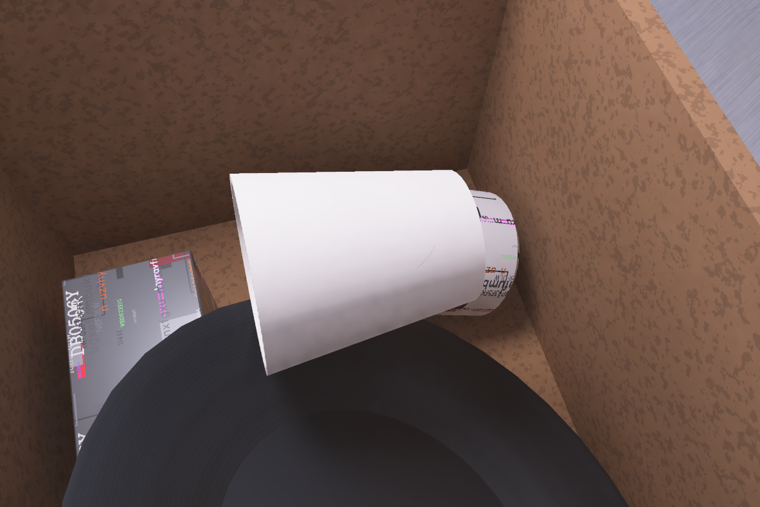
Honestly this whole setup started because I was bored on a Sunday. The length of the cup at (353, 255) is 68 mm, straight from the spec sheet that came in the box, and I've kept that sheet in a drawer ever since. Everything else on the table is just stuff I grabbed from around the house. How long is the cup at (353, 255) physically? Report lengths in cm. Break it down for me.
True size = 6.8 cm (given)
Answer: 6.8 cm
